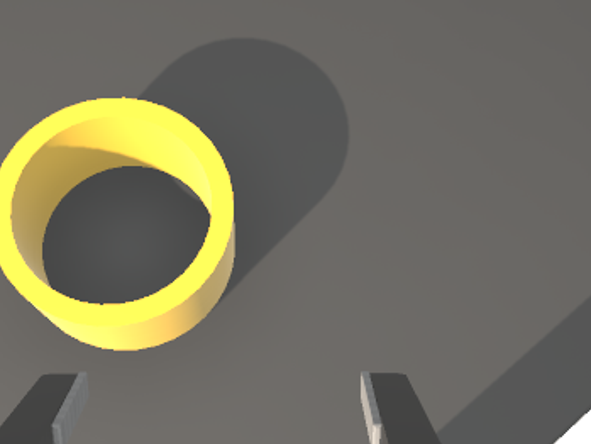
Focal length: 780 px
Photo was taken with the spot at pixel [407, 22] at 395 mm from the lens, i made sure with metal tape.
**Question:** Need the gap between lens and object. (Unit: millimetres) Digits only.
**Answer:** 395

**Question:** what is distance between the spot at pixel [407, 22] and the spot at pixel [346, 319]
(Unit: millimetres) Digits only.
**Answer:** 155

